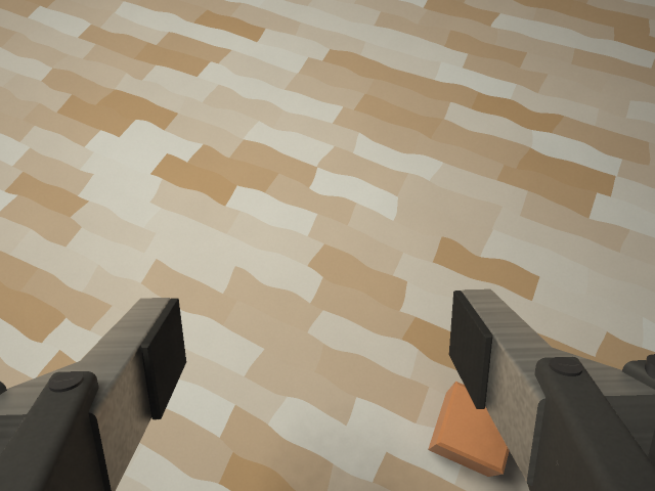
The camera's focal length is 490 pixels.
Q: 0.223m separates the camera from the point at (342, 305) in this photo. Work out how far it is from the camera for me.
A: It's 0.223m away.
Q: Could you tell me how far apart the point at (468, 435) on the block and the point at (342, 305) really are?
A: 0.078m
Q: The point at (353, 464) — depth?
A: The depth is 0.192m.
